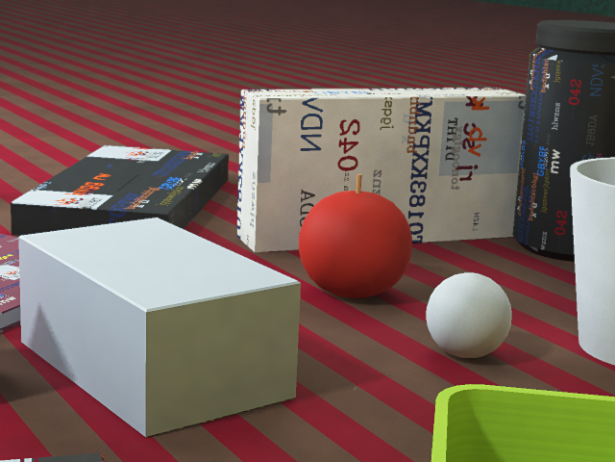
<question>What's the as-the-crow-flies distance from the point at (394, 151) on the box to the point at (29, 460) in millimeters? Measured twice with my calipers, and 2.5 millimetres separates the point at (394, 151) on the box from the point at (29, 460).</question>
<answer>That 2.5 millimetres doesn't fit this picture. I'd estimate 389 millimetres.</answer>
